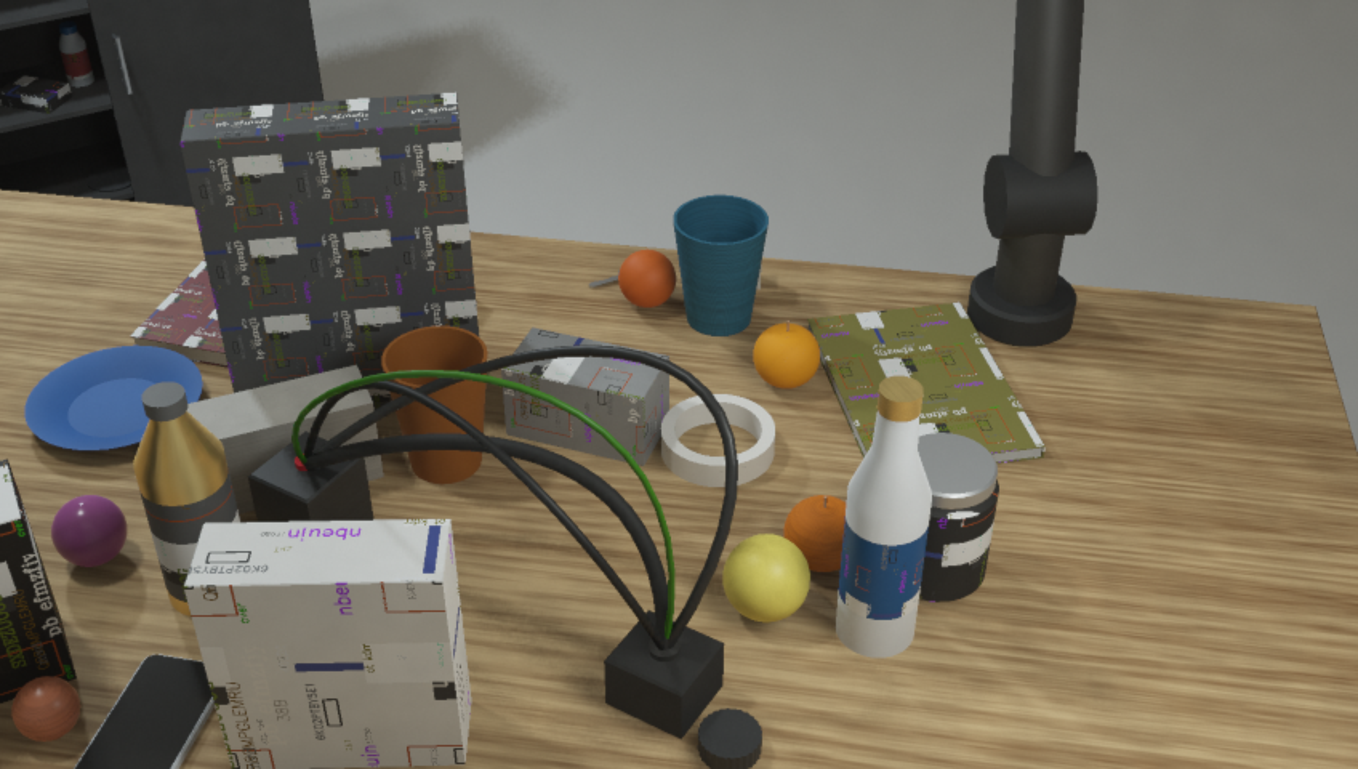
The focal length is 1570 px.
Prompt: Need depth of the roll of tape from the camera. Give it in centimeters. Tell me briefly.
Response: Depth: 131.9 centimetres.

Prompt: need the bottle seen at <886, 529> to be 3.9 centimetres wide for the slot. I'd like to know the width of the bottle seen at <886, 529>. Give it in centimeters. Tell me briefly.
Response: That'd be about 5.8 centimetres.

